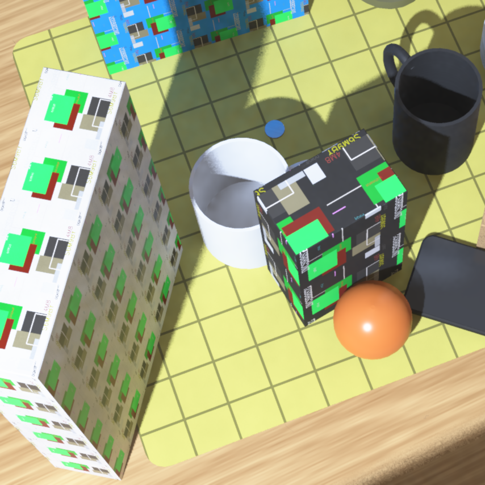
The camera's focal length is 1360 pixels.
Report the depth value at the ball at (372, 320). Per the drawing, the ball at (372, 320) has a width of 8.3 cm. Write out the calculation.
Actual span = 8.3 cm (as stated)
Edge pixels: (345, 292), (400, 348)
Apparent span = √((400 - 345)² + (348 - 292)²) = 78 px
Distance = focal length × actual span / apparent span = 1360 × 8.3 / 78 = 144.7 cm
